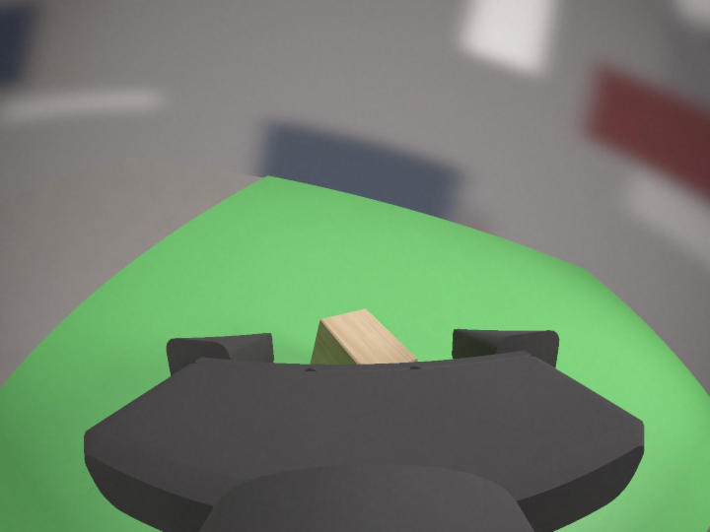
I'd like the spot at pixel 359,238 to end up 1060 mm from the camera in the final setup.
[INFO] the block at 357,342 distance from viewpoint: 142 mm
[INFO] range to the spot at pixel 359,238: 414 mm
